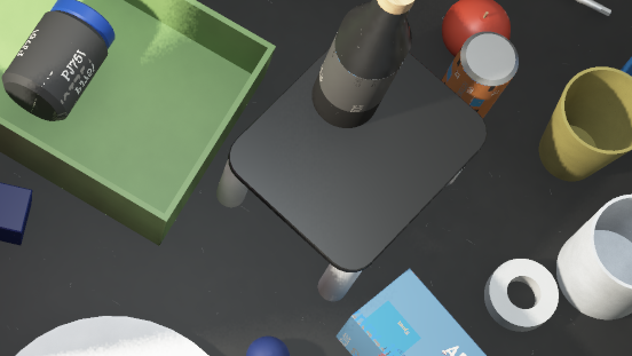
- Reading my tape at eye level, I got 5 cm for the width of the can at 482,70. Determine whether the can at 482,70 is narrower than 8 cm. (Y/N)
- Y
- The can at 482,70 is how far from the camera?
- 157 cm
